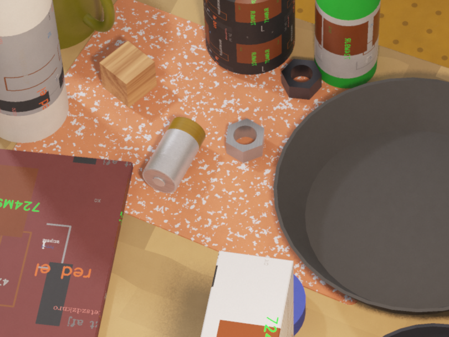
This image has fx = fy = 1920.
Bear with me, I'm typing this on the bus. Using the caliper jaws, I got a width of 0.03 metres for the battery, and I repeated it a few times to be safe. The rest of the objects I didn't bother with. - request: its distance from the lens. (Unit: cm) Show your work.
Physical span ≈ 3.0 cm (from the question)
Endpoints: (158, 145), (190, 164)
Span in pixels = √((190 - 158)² + (164 - 145)²) = 37 px
Depth = focal length · physical span / span in pixels = 1920 · 3.0 / 37 = 155.7 cm
